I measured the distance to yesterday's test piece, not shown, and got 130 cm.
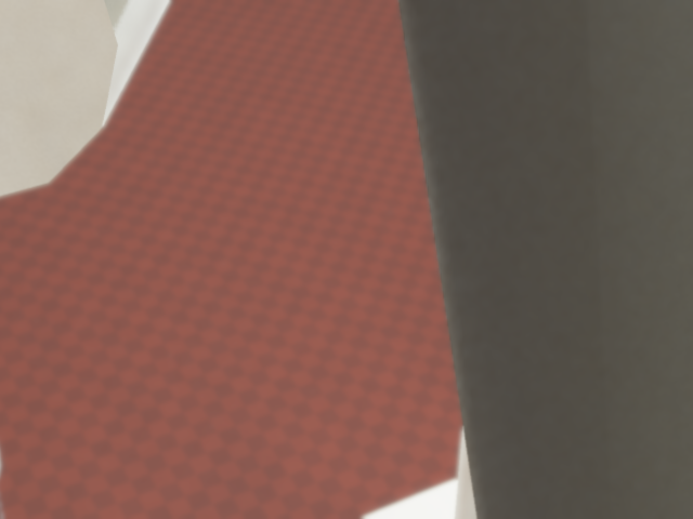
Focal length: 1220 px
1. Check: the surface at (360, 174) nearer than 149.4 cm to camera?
No.
